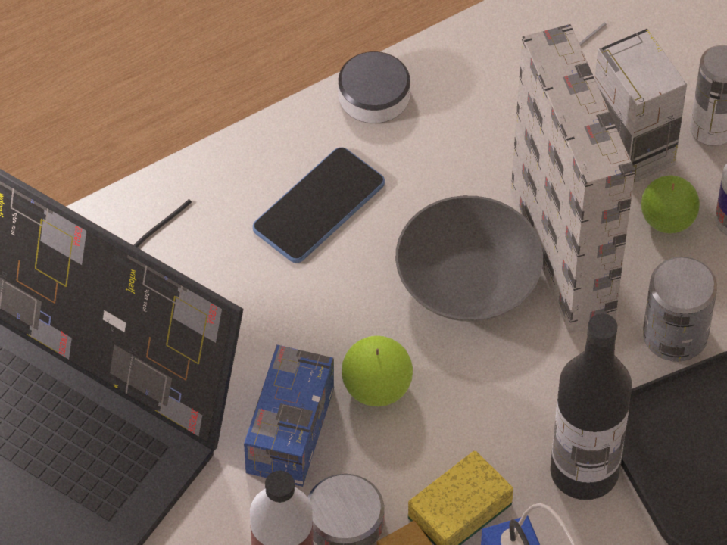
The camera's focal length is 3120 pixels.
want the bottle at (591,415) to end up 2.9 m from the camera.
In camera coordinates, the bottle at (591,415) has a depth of 3.2 m.
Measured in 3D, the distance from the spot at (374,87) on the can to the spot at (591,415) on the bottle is 0.6 m.
